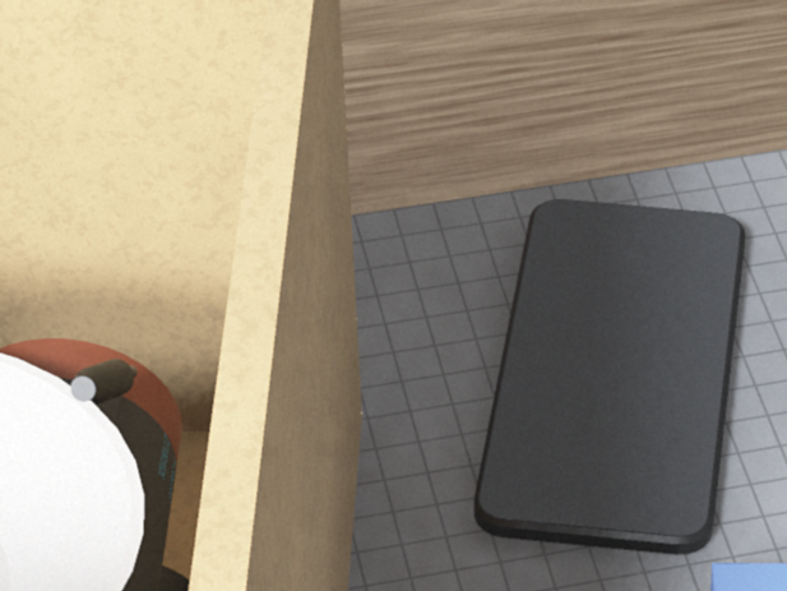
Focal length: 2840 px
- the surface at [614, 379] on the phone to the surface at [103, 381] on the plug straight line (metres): 0.236
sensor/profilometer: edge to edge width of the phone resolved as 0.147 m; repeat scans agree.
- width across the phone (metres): 0.147
